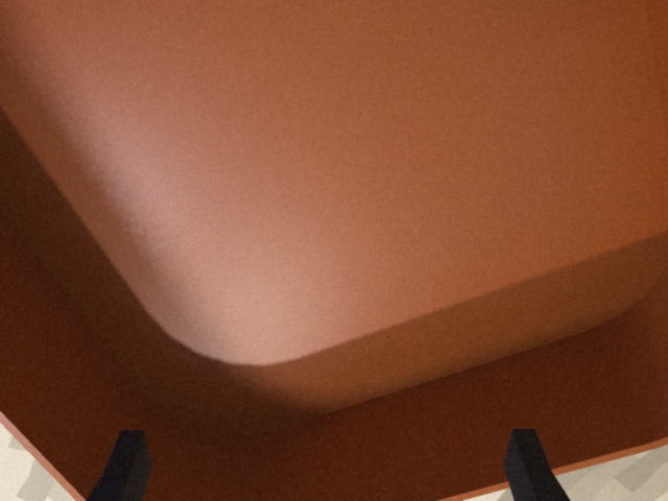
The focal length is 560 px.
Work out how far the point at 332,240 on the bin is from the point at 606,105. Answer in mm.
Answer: 133
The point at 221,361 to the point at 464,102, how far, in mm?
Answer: 183
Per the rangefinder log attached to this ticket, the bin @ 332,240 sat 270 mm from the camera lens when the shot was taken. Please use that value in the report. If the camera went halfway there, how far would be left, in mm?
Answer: 135
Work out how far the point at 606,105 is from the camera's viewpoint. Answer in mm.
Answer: 237
